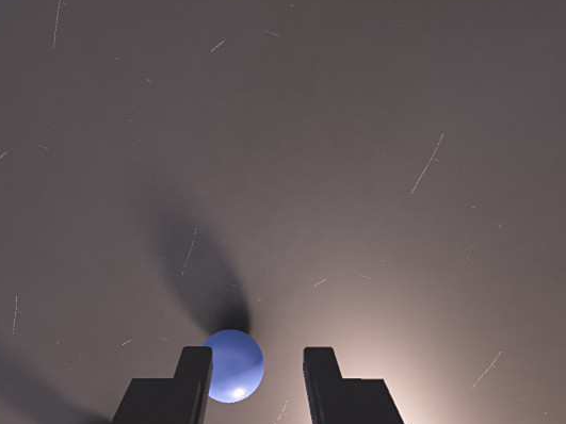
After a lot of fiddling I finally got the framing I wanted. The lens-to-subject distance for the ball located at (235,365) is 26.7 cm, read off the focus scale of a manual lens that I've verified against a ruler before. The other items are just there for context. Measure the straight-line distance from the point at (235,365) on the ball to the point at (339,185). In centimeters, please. Approximately 14.4 cm
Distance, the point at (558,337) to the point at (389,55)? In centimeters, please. Approximately 23.7 cm
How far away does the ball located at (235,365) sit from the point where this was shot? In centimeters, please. 26.7 cm
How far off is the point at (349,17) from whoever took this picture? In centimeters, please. Approximately 22.7 cm
